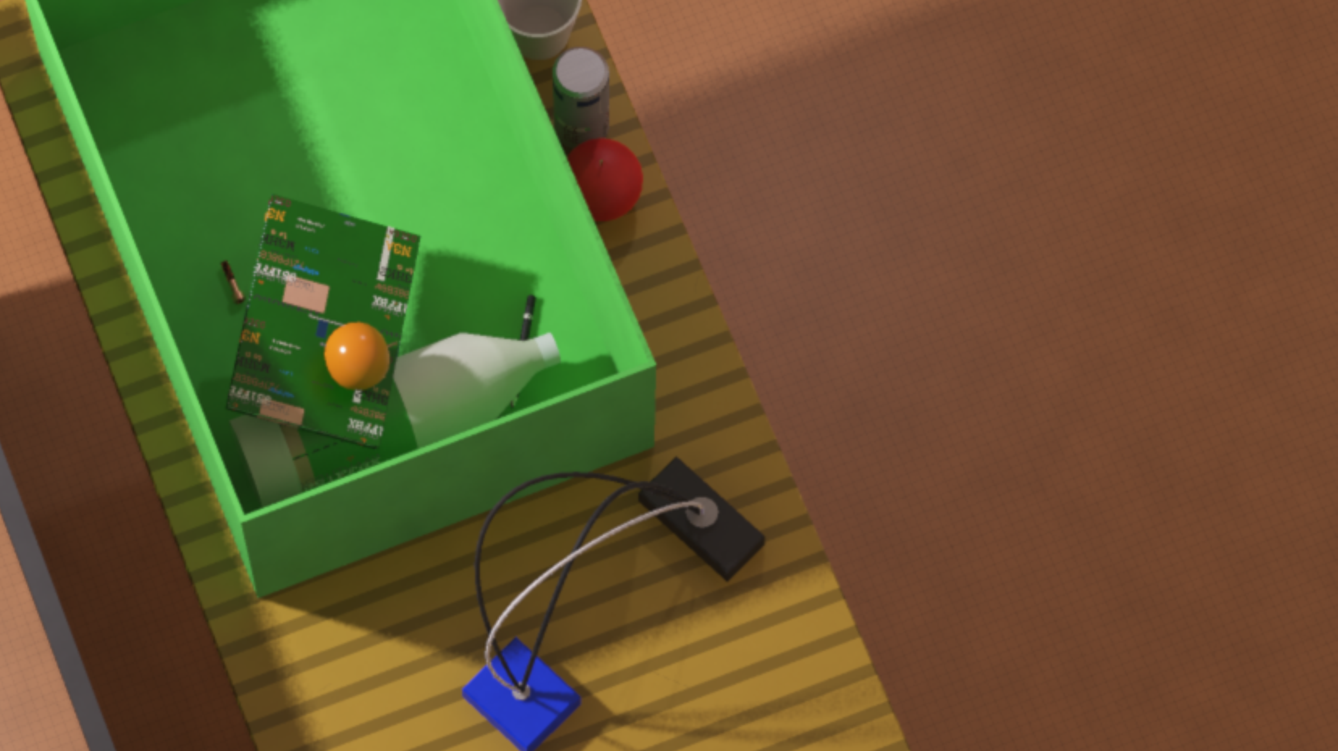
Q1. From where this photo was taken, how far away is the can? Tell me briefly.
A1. The camera is 4.58 m from the can.

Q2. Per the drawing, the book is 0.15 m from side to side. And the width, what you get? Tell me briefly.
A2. The answer is 0.15 m.

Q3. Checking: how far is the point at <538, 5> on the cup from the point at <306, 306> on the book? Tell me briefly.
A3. It comes to 0.45 m.

